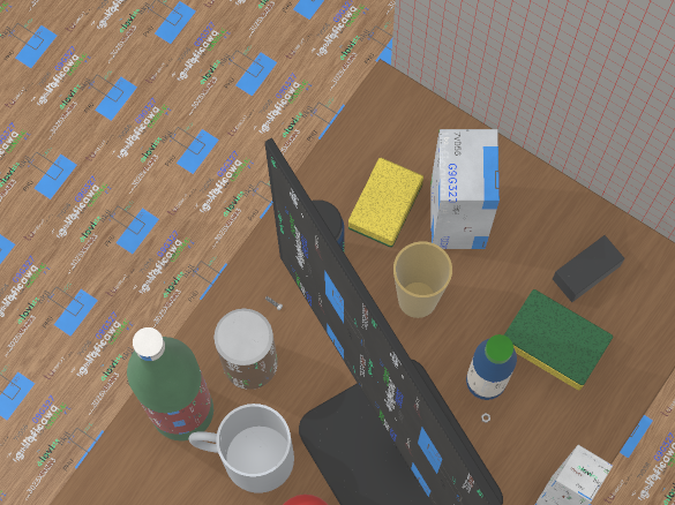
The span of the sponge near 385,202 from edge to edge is 6 cm.
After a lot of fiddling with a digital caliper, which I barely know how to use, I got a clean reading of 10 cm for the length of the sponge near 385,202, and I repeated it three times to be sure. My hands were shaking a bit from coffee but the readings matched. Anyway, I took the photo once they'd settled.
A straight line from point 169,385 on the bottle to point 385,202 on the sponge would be 42 cm long.
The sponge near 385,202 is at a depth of 175 cm.
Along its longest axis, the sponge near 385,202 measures 10 cm.
